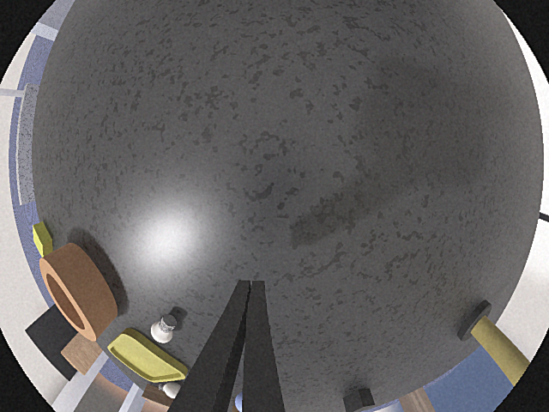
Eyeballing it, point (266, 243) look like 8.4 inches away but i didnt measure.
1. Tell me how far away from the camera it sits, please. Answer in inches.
The depth of point (266, 243) is 4.6 inches.
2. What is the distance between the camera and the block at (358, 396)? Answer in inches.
Along the camera's viewing axis, the block at (358, 396) is 6.5 inches out.
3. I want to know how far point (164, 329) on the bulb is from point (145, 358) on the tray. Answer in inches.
Taking depth into account, point (164, 329) on the bulb and point (145, 358) on the tray are 6 inches apart.
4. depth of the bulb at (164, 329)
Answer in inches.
Relative to the camera, the bulb at (164, 329) sits at a depth of 4.7 inches.
